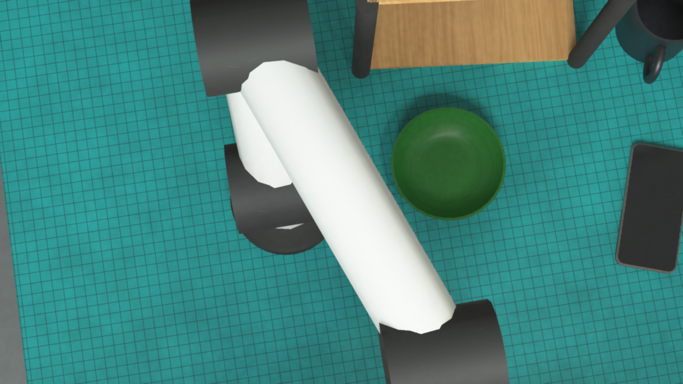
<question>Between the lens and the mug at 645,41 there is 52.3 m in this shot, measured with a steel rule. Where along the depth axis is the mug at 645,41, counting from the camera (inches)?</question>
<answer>It looks closer to 52.3 in, so I'd double-check that 52.3 m.</answer>
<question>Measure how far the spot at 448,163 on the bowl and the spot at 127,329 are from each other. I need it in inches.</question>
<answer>16 in</answer>
